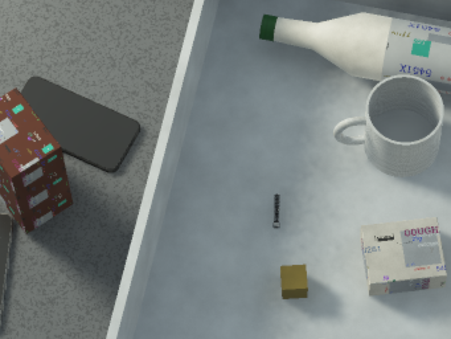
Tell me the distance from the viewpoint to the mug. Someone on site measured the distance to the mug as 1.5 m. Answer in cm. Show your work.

Depth = 150.0 cm (as stated)
Answer: 150.0 cm
